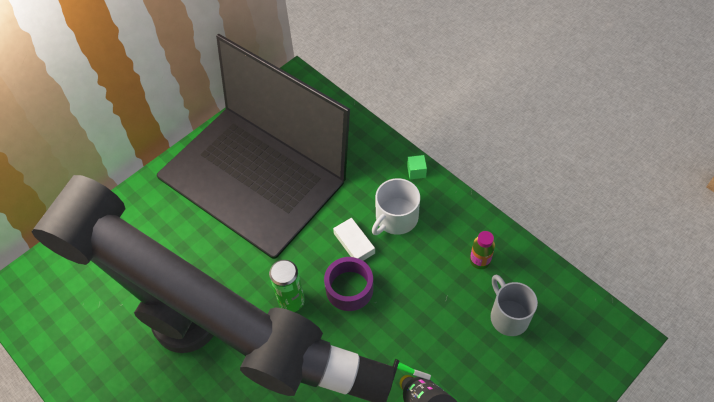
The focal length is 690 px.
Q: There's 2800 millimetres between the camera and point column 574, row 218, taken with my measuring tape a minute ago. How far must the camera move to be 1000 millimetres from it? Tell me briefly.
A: That would be 1800 millimetres.
